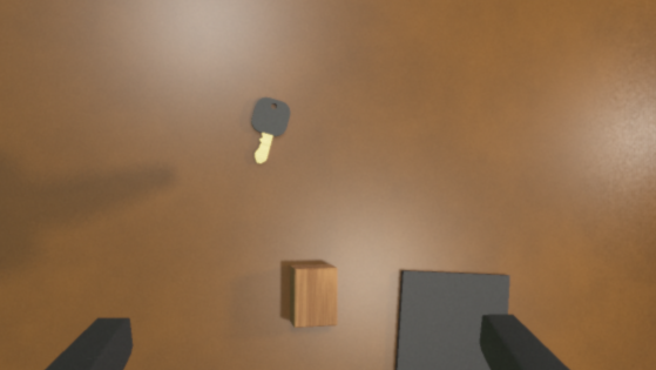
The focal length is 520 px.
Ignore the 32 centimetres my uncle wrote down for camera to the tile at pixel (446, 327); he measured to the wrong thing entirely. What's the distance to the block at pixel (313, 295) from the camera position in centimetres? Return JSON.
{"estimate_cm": 32.7}
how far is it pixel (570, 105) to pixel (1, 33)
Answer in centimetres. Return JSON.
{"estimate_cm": 38.9}
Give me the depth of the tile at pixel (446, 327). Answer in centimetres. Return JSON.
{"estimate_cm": 36.4}
